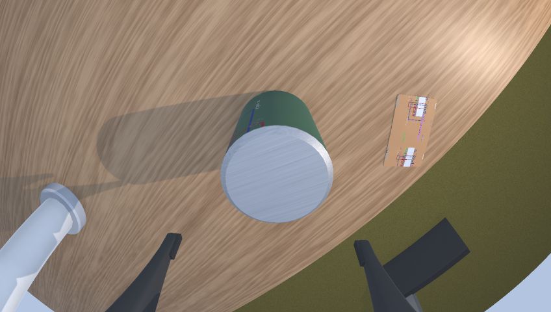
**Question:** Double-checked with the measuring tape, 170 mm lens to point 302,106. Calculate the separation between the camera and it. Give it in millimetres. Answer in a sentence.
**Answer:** That's 170 mm.

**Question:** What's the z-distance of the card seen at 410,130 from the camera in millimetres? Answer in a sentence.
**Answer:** It's 208 mm away.

